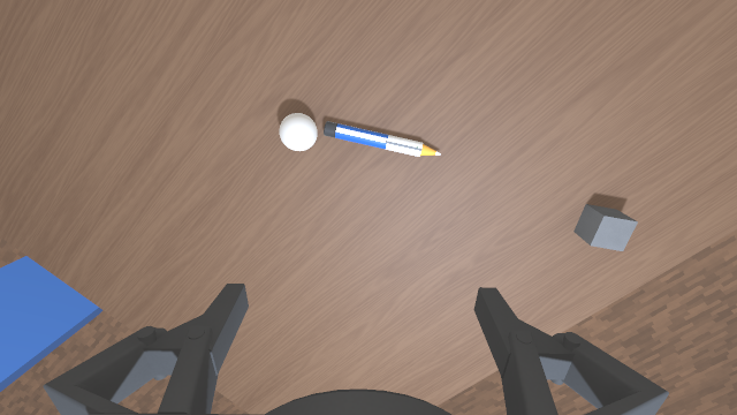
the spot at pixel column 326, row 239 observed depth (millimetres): 417
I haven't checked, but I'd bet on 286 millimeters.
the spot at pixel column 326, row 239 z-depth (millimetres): 417
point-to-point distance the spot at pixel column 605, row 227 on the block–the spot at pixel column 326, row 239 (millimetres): 312
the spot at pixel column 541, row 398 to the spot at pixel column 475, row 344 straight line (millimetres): 415
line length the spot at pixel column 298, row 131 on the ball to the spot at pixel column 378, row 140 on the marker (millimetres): 83
